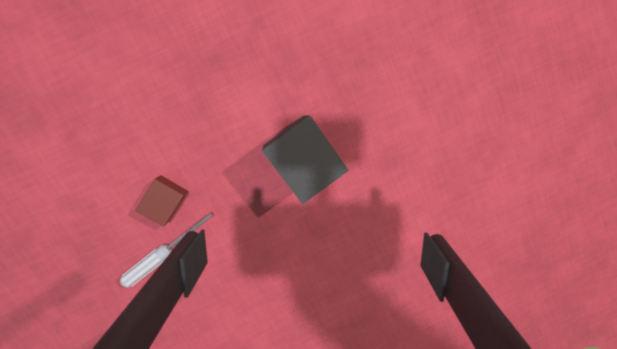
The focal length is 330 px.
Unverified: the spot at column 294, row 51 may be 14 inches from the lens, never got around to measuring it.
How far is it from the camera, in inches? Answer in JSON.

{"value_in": 12.2}

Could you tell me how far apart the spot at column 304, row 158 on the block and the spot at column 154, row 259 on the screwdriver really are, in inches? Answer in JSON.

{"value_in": 7.1}

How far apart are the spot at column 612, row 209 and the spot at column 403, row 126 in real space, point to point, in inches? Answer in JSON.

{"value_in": 10.9}

